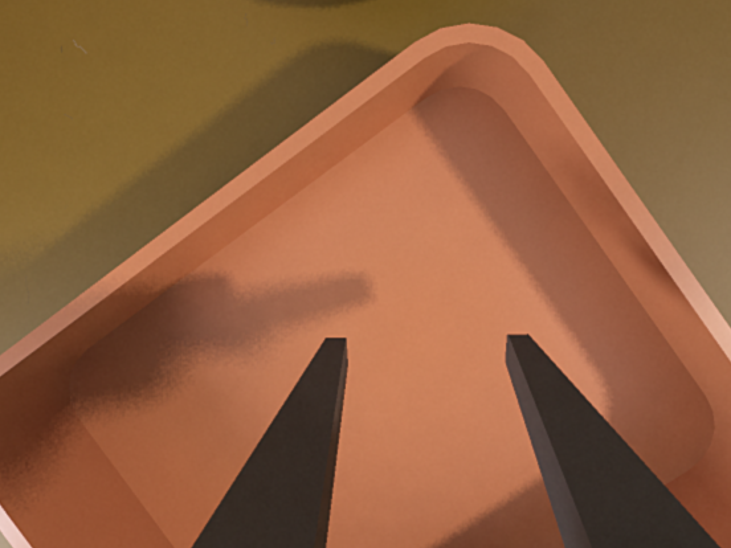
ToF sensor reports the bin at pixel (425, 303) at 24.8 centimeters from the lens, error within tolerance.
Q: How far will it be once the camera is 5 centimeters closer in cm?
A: 19.8 centimeters
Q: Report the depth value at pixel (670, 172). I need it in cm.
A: 23.2 centimeters
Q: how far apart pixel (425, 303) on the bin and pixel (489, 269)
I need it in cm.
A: 3.4 centimeters
